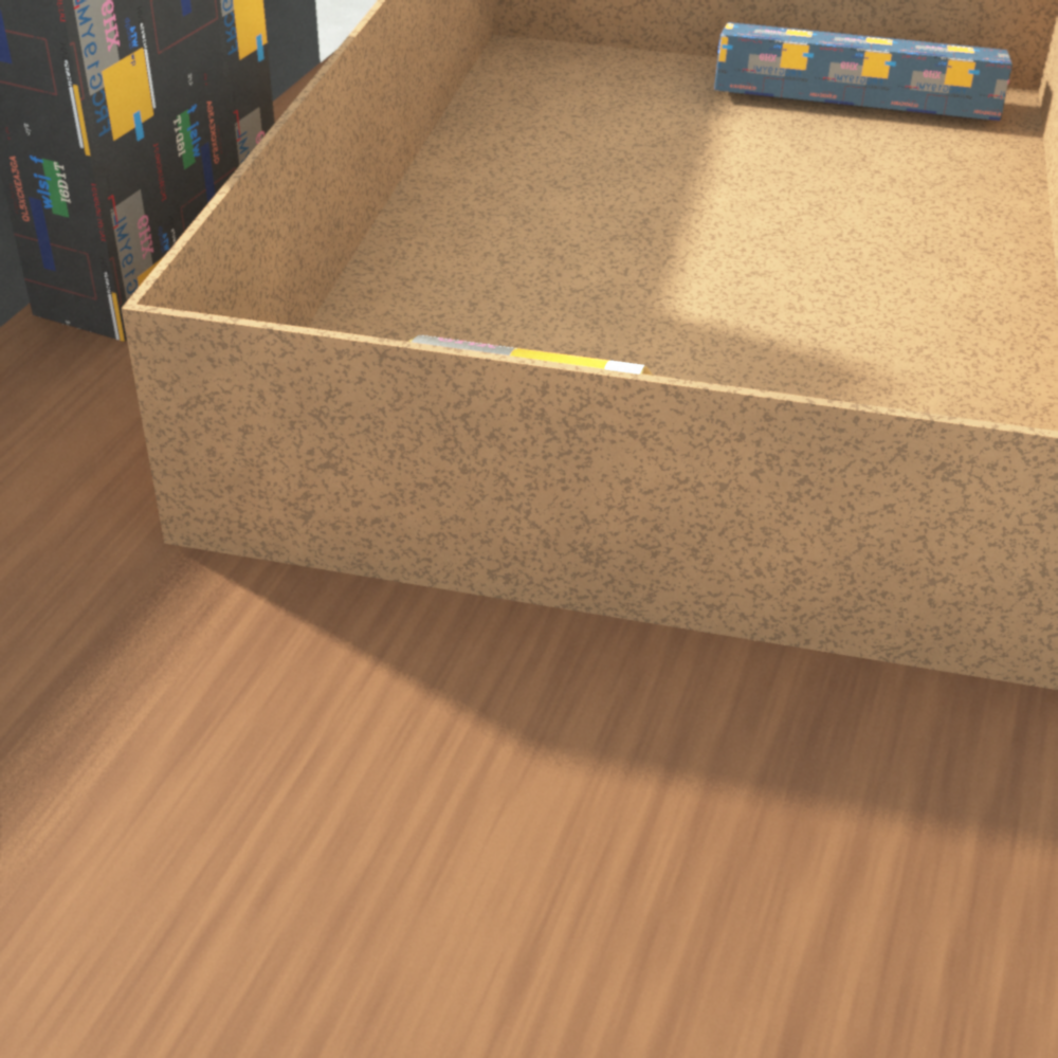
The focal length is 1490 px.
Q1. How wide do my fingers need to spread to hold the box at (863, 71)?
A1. 4.7 cm

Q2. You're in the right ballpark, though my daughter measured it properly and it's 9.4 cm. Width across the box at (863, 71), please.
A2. 9.4 cm, going by the figure you gave.

